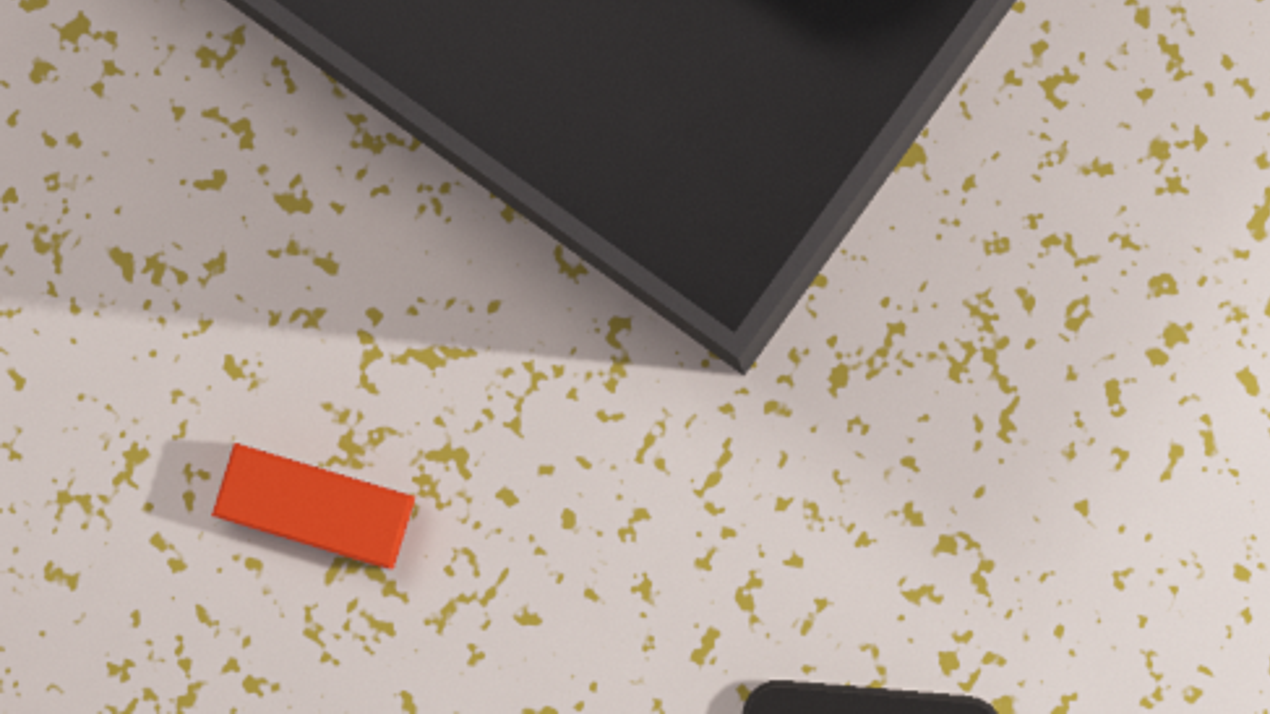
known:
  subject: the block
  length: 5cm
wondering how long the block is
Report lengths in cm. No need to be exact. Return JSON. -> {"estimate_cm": 5}
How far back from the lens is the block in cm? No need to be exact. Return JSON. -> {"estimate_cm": 116}
